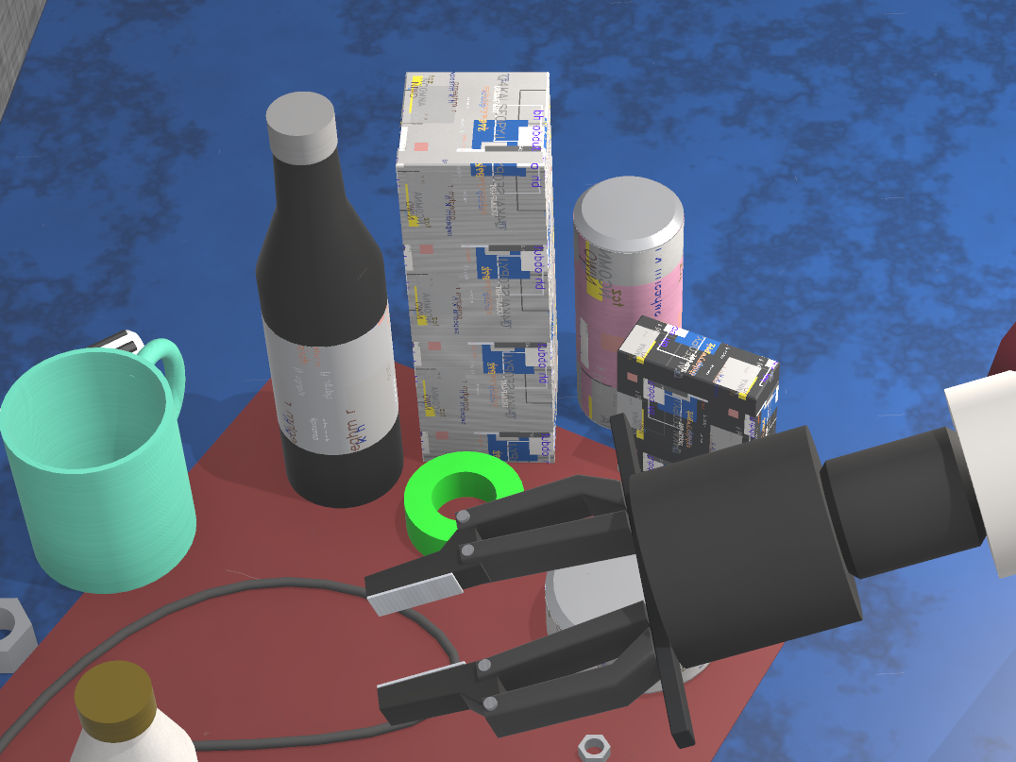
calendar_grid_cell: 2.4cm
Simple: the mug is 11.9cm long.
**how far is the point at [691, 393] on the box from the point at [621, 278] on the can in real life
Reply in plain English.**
6.4cm

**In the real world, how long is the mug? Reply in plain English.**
11.9cm, going by the figure you gave.

